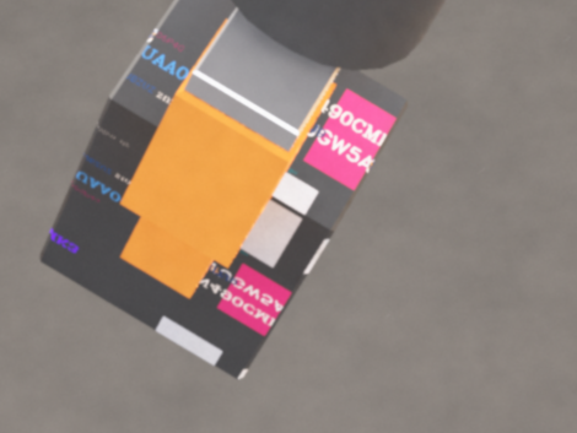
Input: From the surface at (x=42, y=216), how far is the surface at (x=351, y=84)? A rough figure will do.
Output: 141 cm
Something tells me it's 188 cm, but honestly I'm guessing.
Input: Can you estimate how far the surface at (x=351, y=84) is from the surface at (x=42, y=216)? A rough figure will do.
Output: 141 cm
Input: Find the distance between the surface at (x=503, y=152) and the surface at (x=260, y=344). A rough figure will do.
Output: 141 cm
